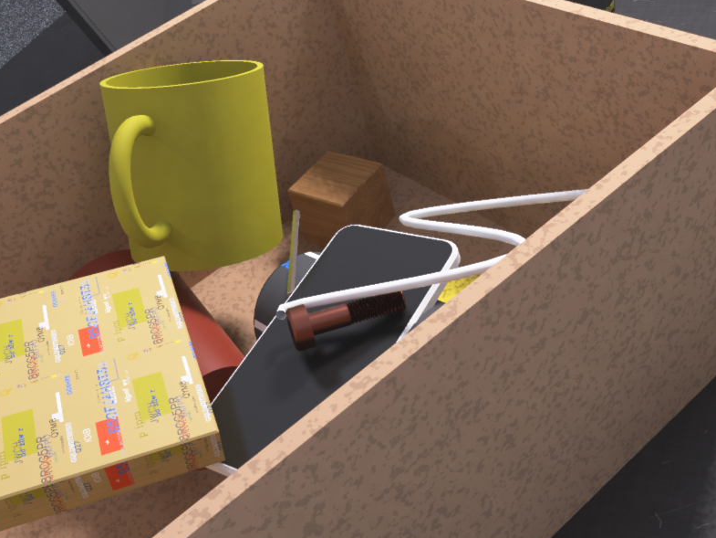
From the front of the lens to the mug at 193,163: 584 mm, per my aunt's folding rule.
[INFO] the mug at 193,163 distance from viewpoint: 584 mm
